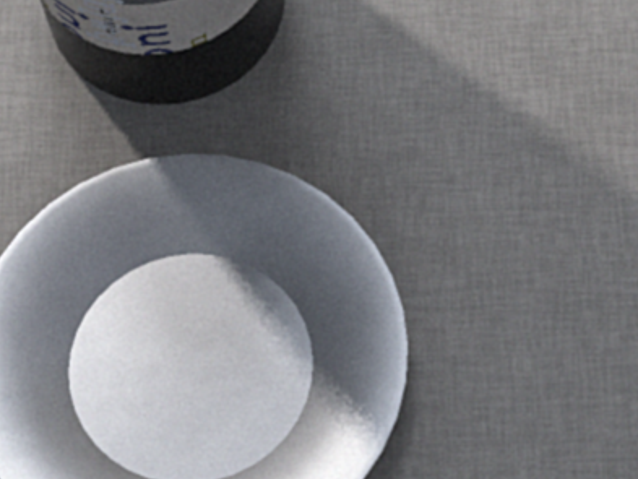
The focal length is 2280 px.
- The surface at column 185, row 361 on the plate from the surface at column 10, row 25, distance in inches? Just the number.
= 5.9
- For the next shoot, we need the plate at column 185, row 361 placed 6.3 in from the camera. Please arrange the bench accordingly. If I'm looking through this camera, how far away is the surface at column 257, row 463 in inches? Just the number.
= 30.5
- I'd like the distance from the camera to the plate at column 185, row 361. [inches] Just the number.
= 31.1
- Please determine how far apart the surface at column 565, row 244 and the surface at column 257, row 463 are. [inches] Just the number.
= 5.3
